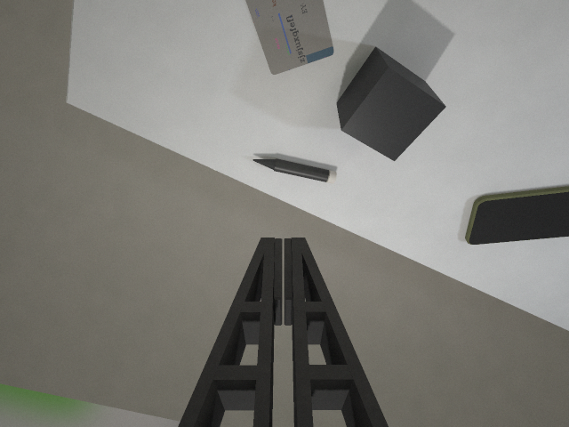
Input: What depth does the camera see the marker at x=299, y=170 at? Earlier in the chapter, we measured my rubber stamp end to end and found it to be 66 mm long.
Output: It's 313 mm away.
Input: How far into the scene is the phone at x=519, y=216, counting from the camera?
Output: That's 342 mm.
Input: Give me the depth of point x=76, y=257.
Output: 1818 mm or so.
